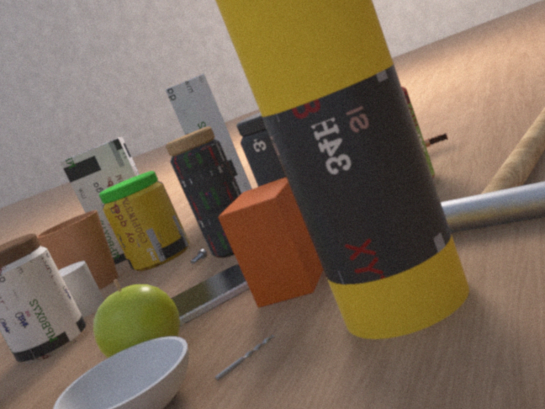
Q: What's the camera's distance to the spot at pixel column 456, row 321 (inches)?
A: 14.7 inches, roughly.
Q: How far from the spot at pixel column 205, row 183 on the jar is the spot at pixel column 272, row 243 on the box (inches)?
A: 8.7 inches
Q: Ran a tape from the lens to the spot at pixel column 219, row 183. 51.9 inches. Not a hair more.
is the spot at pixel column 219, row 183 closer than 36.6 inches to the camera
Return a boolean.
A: false
